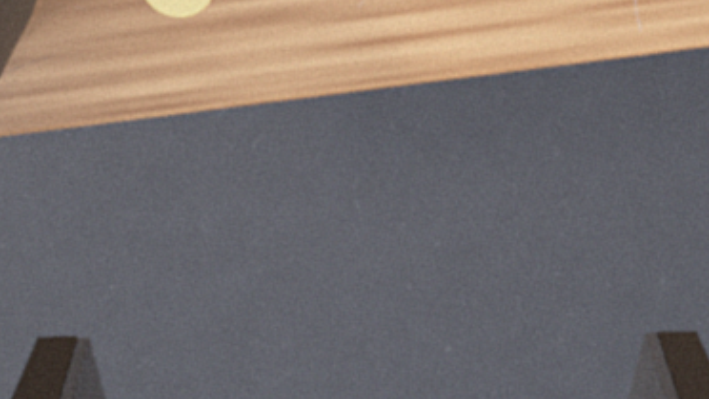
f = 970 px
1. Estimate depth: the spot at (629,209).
The depth is 1.175 m.
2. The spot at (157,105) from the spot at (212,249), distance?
Close to 0.937 m.
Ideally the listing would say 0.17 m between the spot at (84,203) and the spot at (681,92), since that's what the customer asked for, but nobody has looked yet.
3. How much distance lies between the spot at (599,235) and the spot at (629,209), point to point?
Looks like 0.052 m.
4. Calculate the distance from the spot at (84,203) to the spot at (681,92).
Roughly 0.698 m.
